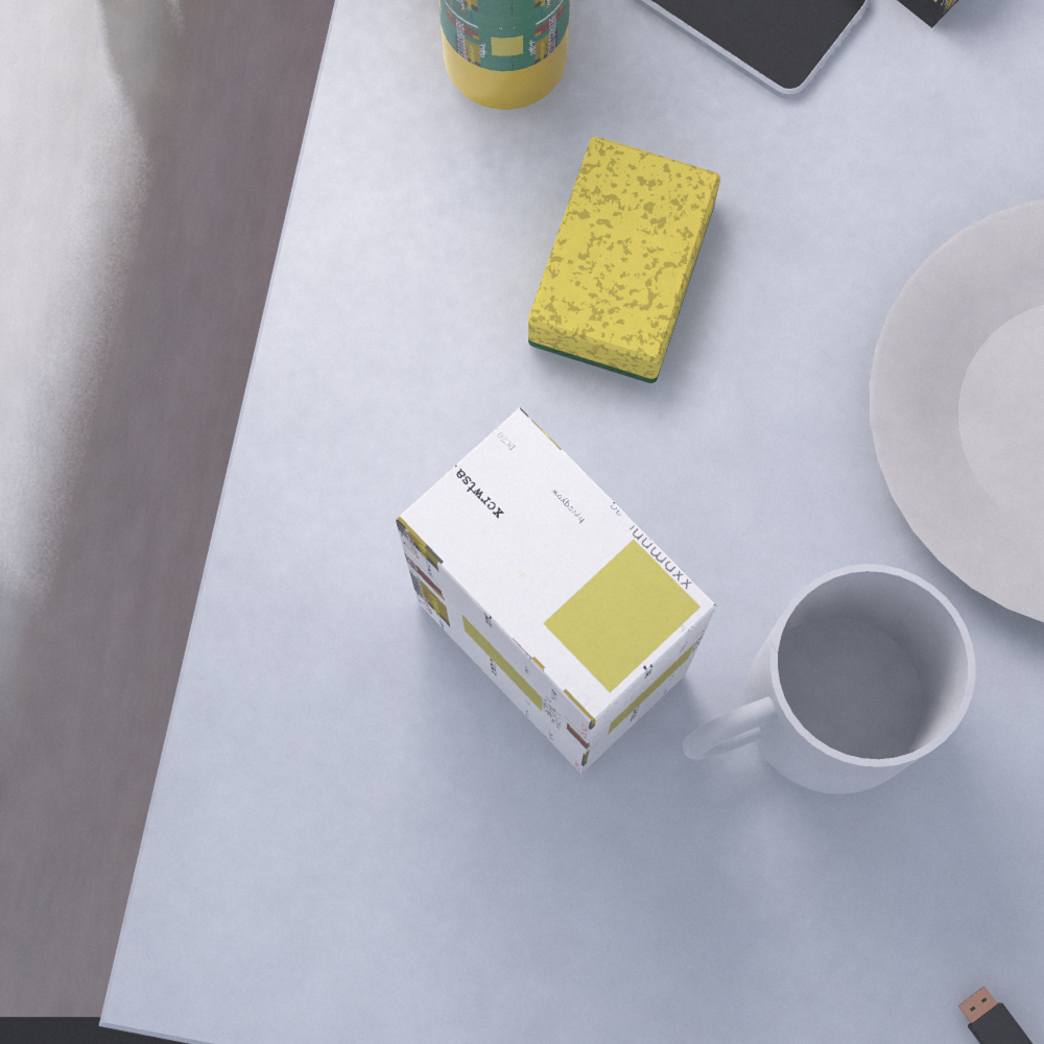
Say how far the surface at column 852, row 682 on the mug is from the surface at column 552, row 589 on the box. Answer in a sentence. That's roughly 202 mm.
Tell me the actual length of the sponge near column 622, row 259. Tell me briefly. 101 mm end to end.
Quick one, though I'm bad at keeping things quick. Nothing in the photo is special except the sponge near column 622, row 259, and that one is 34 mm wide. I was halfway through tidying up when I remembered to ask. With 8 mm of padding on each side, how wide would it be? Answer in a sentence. Going by the figure you gave, it's 50 mm.
